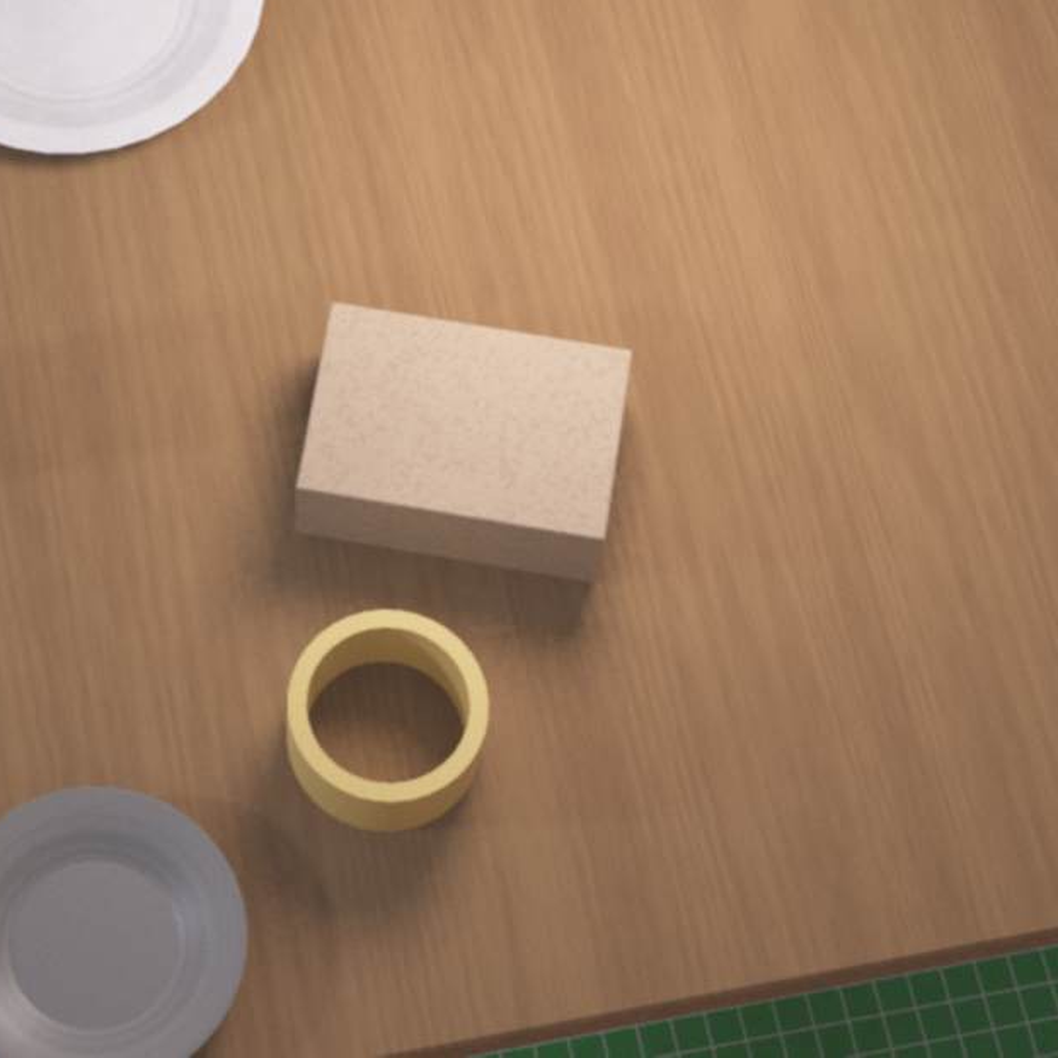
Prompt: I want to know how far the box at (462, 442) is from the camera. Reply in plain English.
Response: Roughly 1.49 m.

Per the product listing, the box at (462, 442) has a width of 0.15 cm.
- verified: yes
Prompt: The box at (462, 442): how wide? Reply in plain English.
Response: Roughly 0.15 m. The 0.15 cm figure must have the wrong number or unit.

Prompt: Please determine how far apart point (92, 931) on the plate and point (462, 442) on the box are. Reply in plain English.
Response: It comes to 0.29 m.

